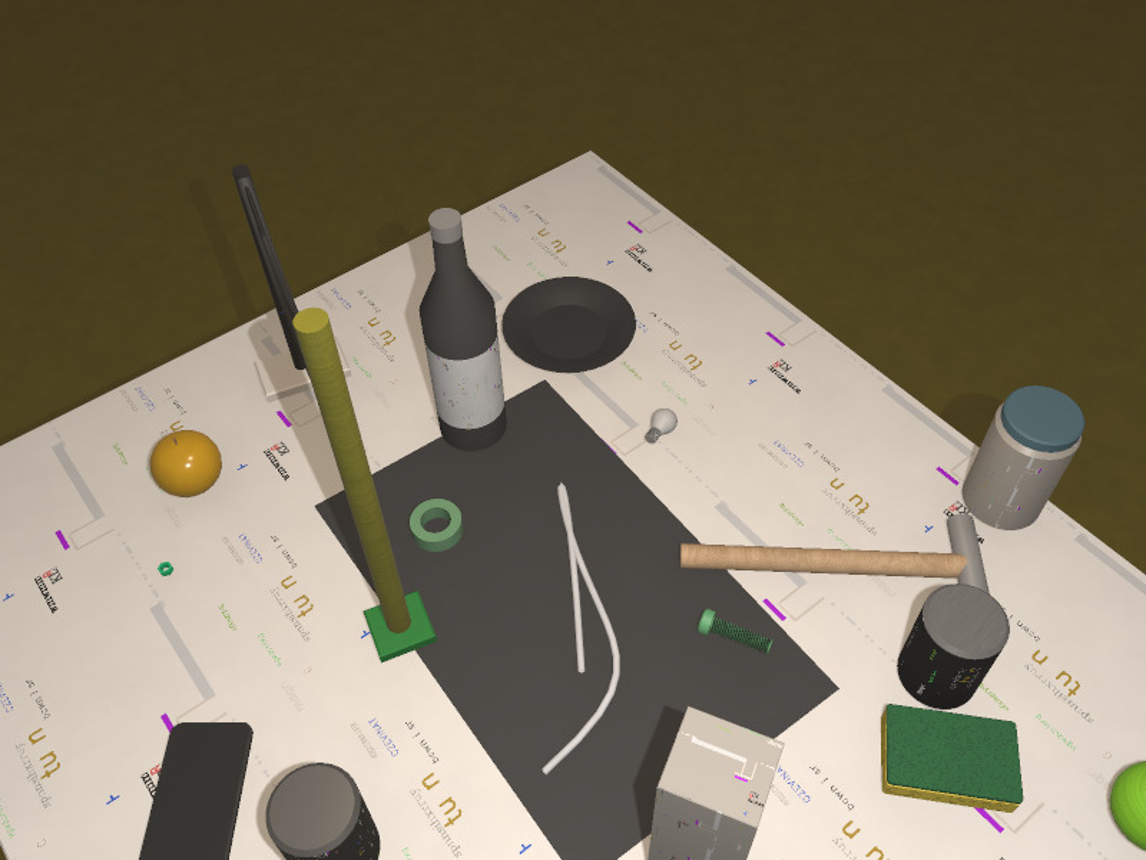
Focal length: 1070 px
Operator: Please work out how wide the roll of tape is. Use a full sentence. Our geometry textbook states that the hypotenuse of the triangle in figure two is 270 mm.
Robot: The roll of tape measures 54 mm across.
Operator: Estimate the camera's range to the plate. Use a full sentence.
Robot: The plate sits 1311 mm from the camera.
